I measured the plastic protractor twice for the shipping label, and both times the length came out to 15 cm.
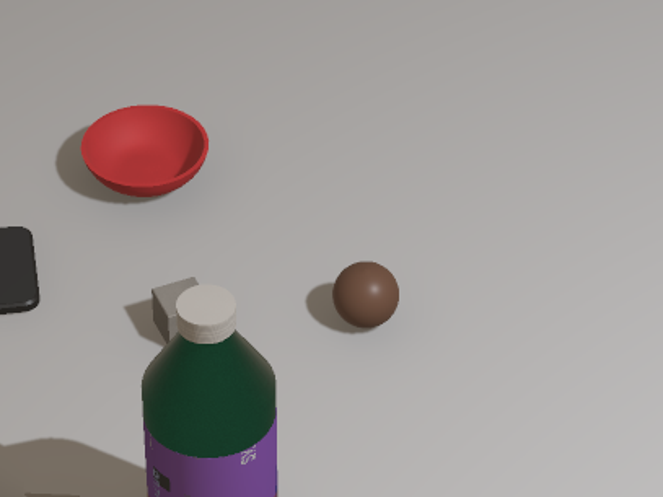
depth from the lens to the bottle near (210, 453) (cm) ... 134
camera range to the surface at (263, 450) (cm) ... 136
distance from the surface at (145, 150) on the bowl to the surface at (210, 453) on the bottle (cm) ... 39
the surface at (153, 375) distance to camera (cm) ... 134
